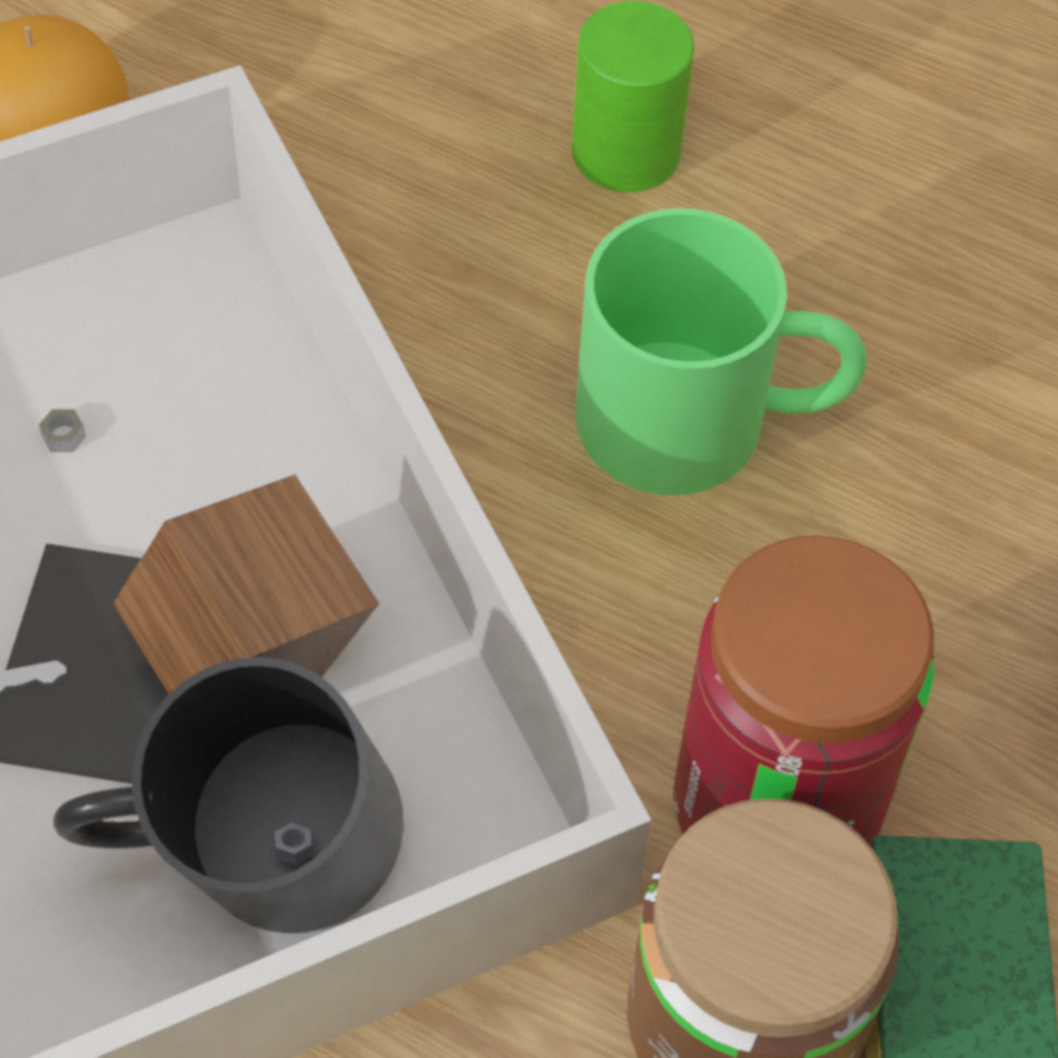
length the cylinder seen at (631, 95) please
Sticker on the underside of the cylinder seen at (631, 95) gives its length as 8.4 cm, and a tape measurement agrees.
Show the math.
True span = 8.4 cm (as stated)
Answer: 8.4 cm
